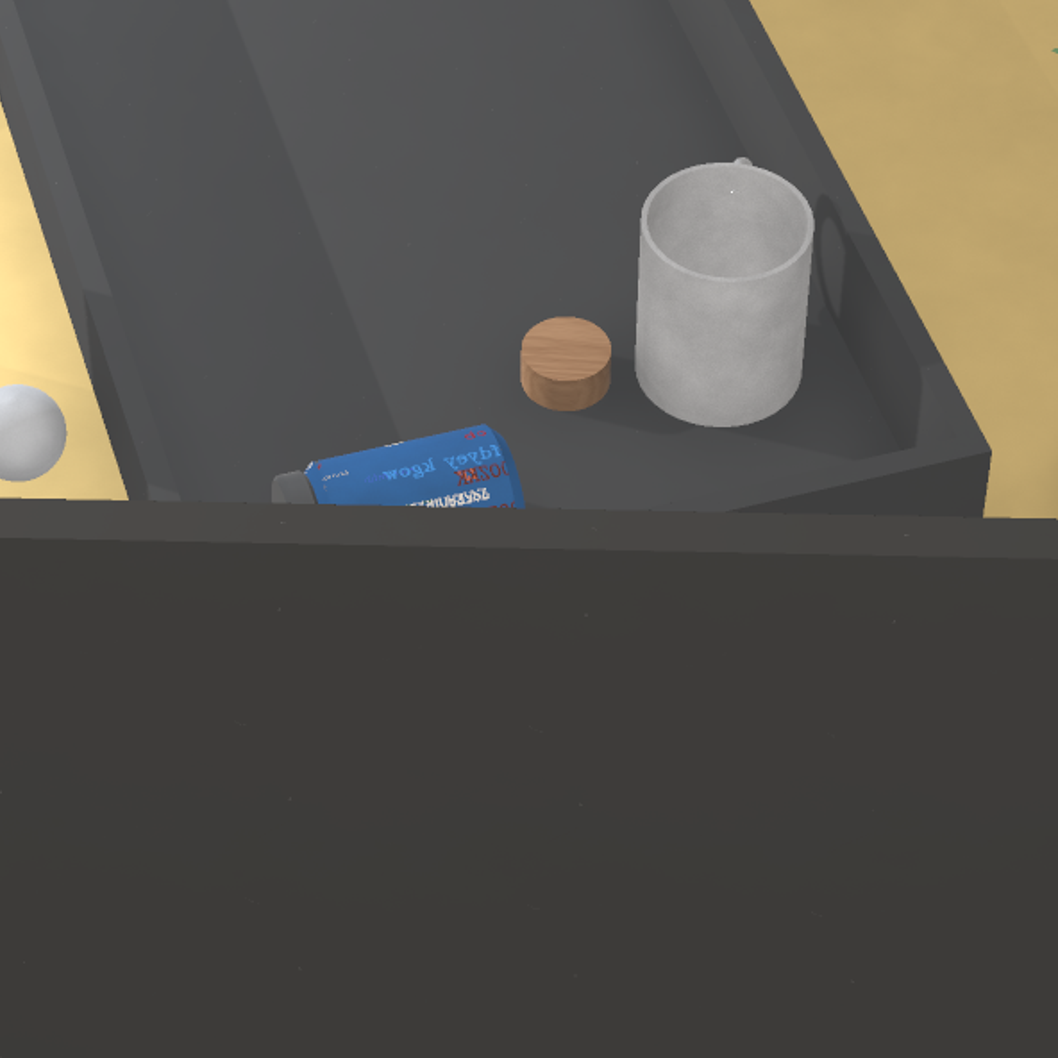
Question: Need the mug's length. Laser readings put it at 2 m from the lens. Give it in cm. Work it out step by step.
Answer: Distance ≈ 200.0 cm, as given
Edges: (718, 426), (729, 164)
Size in pixels = √((729 − 718)² + (426 − 164)²) = 262 px
Focal length ≈ 3900 px
True size = distance × size in pixels ÷ focal length = 200.0 × 262 ÷ 3900 = 13.4 cm
